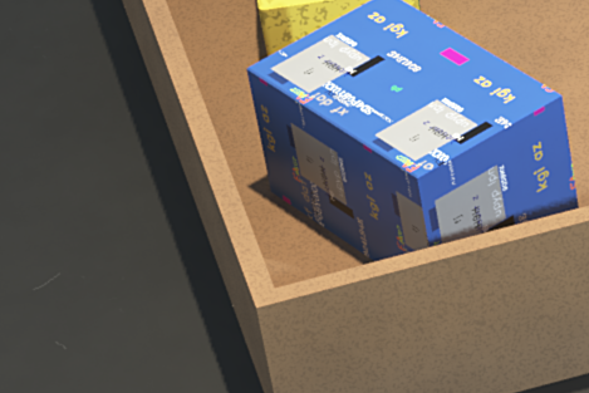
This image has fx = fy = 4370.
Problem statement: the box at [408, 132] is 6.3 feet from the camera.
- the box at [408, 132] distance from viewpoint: 6.3 feet
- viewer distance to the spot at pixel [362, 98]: 6.4 feet
